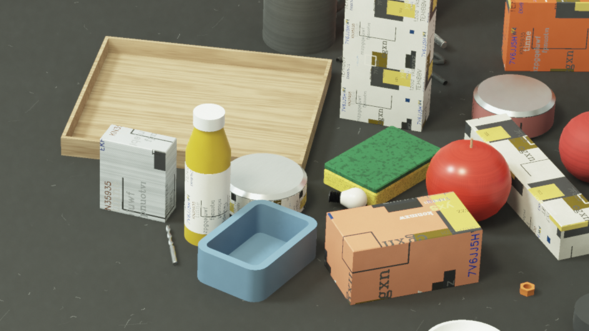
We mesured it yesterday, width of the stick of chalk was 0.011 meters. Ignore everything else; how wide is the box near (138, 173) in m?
roughly 0.07 meters
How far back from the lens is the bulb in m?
roughly 2.66 meters
